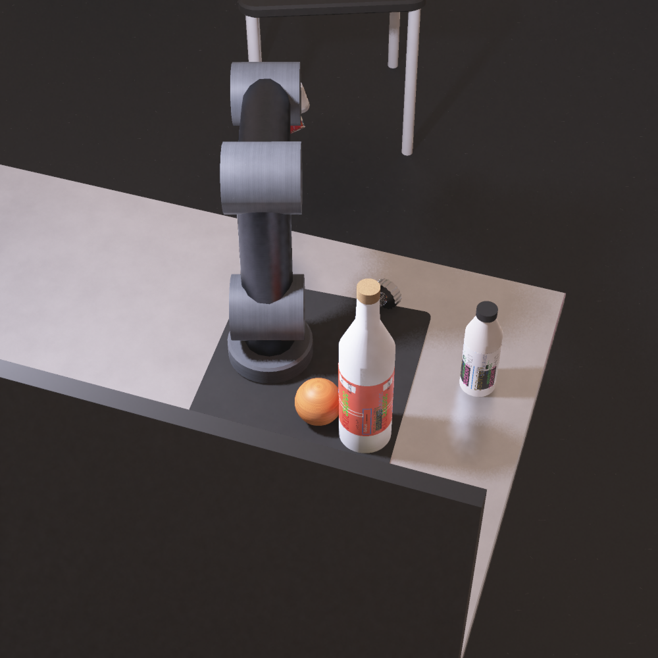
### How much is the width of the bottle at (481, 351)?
roughly 0.05 m

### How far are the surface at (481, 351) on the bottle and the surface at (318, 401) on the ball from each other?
Roughly 0.24 m in a straight line.

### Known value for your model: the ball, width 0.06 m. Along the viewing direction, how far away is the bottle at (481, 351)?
The camera is 1.66 m from the bottle at (481, 351).

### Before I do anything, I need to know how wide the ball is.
0.06 m

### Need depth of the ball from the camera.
The depth is 1.65 m.

